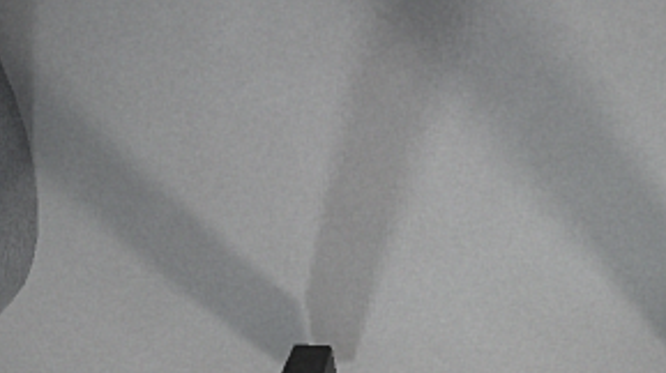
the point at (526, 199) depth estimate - 0.082 m.
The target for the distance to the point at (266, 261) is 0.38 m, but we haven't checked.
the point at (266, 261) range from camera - 0.096 m.
